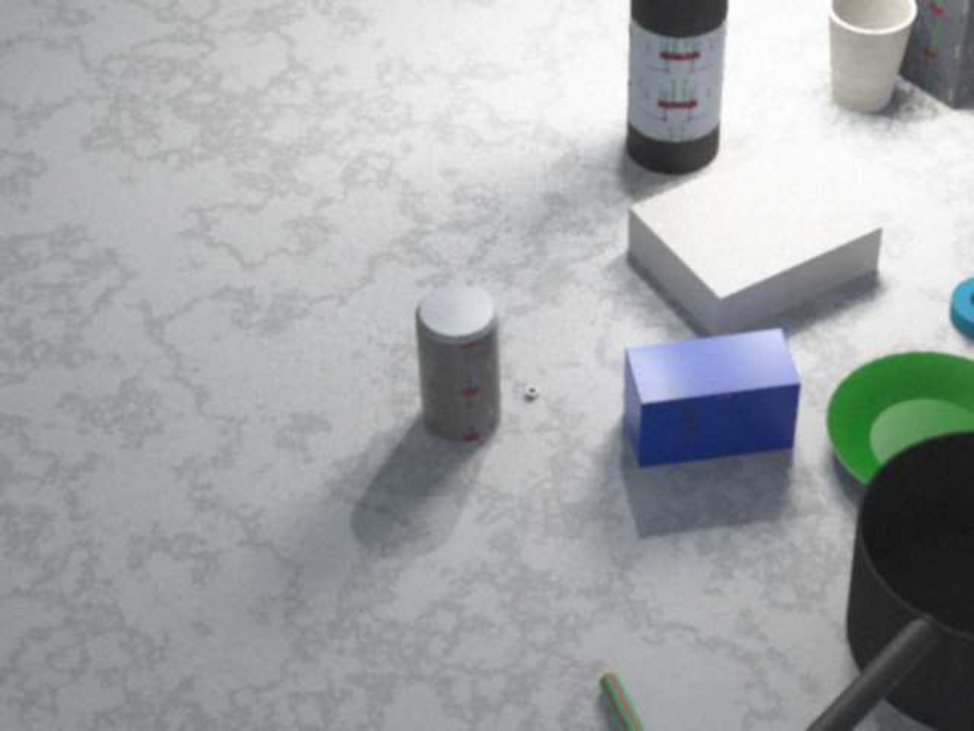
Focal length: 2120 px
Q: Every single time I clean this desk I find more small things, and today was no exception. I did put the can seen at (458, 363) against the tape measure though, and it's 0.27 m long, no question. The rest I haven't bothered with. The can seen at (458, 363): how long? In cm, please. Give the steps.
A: Real span = 27.0 cm (from the question)
There's nothing to calculate: the length is 27.0 cm.
